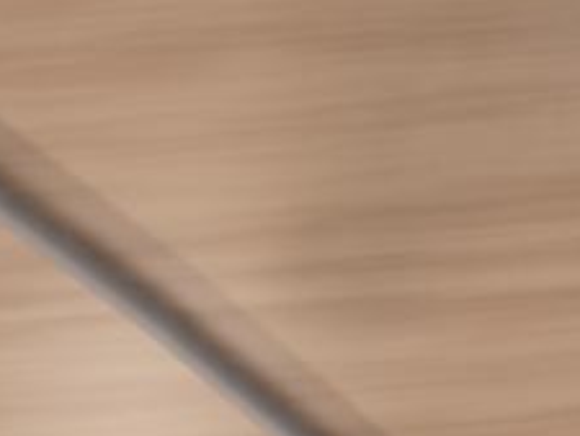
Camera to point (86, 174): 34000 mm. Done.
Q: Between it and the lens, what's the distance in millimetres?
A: 34000 mm can't be right. It looks like about 174 mm.
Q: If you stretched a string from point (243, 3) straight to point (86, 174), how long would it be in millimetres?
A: 35 mm.
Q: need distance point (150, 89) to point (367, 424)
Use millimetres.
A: 62 mm.
